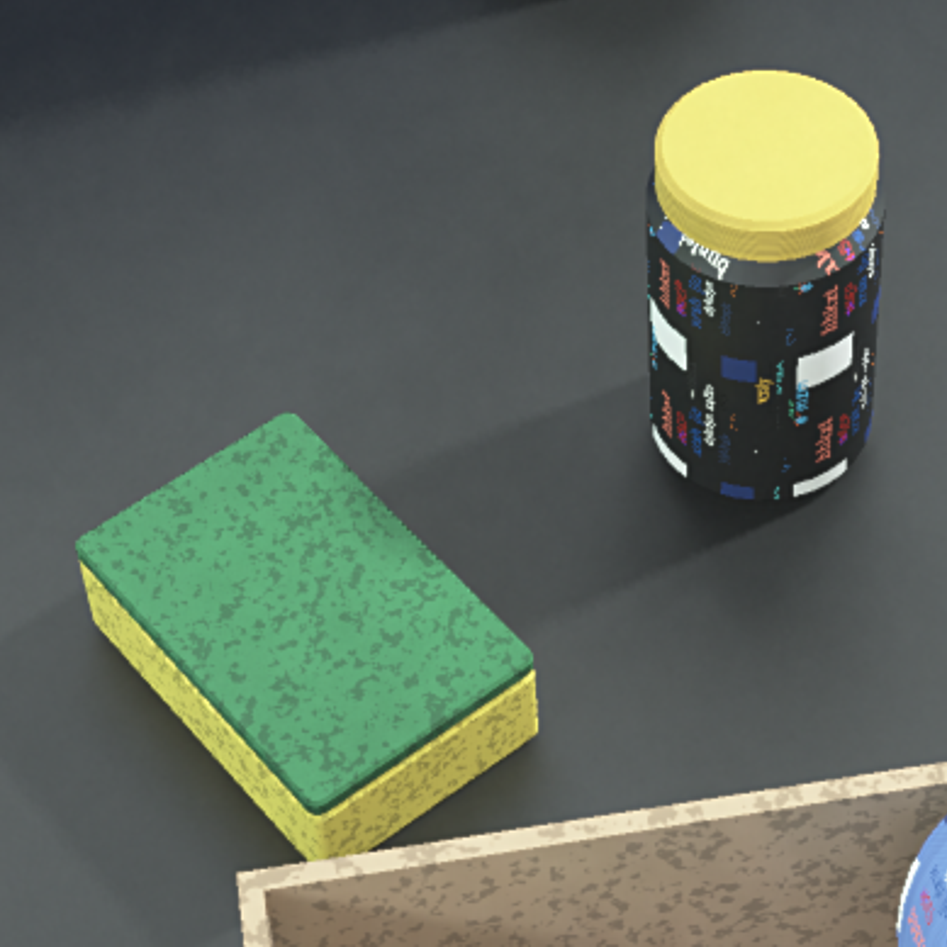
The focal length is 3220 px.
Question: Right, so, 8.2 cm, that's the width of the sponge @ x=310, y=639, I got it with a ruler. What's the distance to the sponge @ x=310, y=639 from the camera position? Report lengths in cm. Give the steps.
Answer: Actual span ≈ 8.2 cm (your figure)
Edge pixels: (197, 734), (415, 539)
Span in pixels = √((415 − 197)² + (734 − 539)²) = 292 px
Distance = focal length × actual span / span in pixels = 3220 × 8.2 / 292 = 90.4 cm
